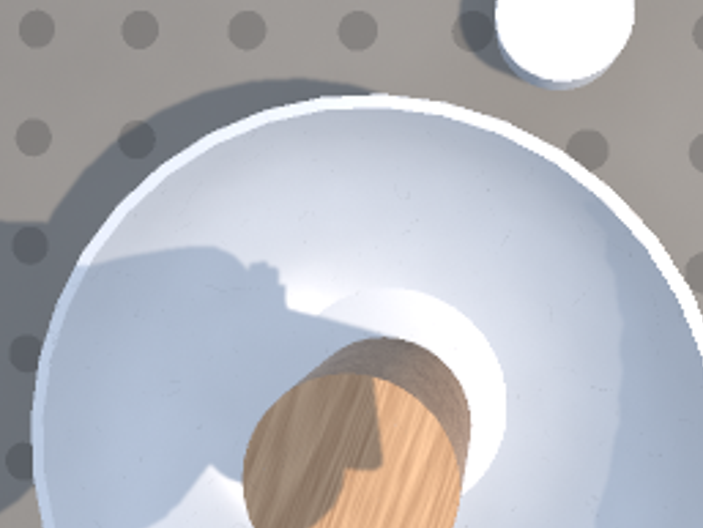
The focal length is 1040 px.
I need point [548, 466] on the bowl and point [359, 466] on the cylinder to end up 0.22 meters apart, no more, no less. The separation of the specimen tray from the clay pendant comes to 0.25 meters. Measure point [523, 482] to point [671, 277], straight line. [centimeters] 8.8 cm.
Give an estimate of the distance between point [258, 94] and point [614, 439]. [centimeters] 14 cm.
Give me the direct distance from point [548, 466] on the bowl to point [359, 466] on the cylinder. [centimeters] 7.8 cm.
